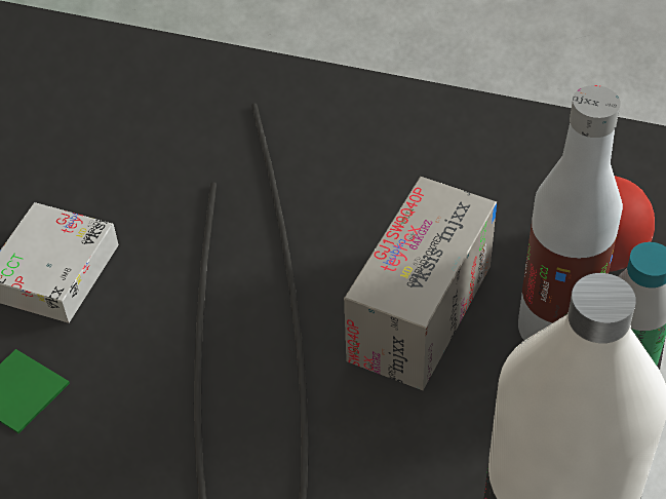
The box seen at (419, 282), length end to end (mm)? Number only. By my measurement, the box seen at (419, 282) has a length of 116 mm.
116
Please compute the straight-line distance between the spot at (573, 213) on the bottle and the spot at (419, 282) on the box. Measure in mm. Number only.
96
